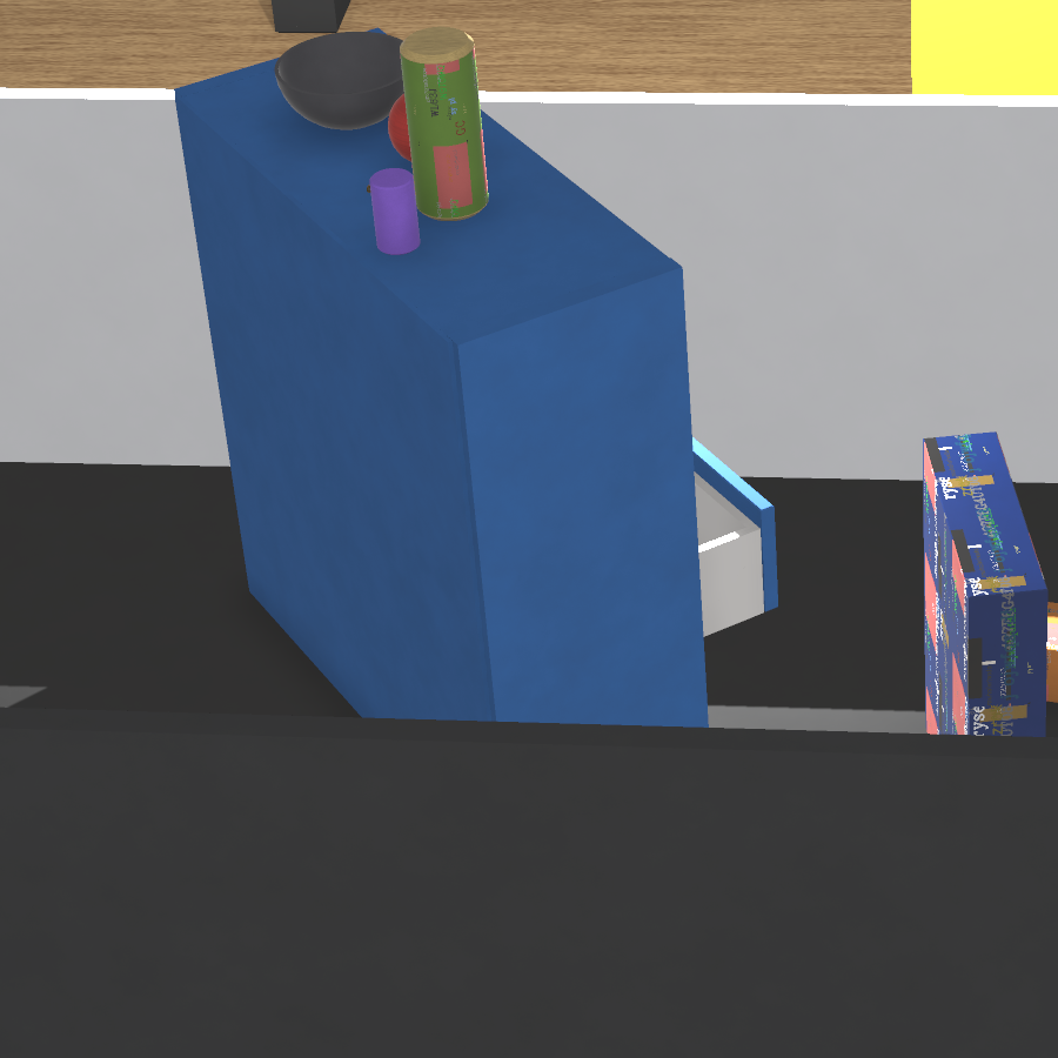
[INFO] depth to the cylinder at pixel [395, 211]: 237 centimeters
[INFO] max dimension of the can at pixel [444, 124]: 14 centimeters
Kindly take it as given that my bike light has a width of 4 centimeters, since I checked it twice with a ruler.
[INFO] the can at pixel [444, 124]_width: 5 centimeters
